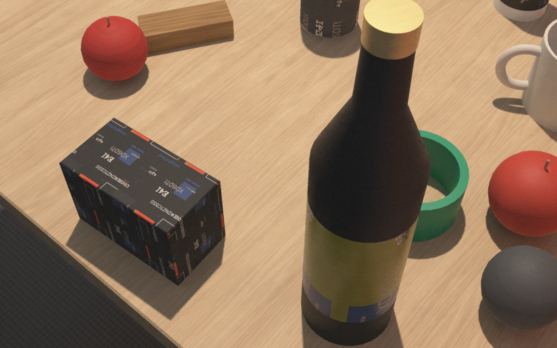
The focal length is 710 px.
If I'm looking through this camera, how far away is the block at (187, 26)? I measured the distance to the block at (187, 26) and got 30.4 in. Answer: 30.4 in
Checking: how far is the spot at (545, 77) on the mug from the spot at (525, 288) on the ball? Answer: 9.7 in
